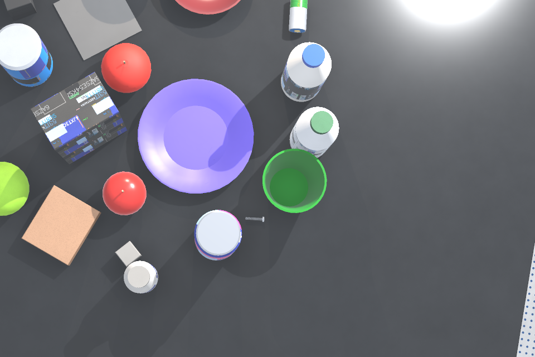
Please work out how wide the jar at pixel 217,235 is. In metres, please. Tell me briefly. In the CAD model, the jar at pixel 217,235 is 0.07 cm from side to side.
It looks closer to 0.07 metres, so I'd double-check that 0.07 cm.
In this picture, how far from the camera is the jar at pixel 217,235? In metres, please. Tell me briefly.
About 1.39 metres from the camera.
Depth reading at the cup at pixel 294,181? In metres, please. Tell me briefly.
1.55 metres or so.
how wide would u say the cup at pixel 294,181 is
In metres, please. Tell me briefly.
Just about 0.09 metres.
